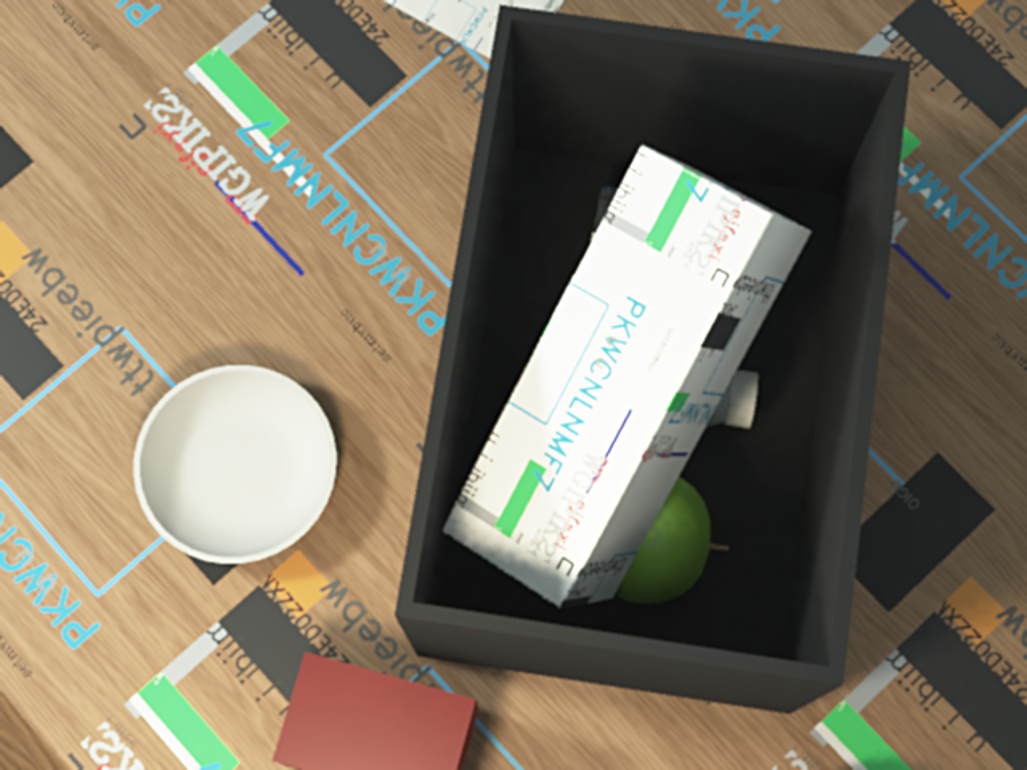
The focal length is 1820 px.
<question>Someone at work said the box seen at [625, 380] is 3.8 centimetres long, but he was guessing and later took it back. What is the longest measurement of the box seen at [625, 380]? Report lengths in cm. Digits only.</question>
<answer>20.8</answer>
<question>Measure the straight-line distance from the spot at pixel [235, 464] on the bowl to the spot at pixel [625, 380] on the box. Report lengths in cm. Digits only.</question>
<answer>25.8</answer>
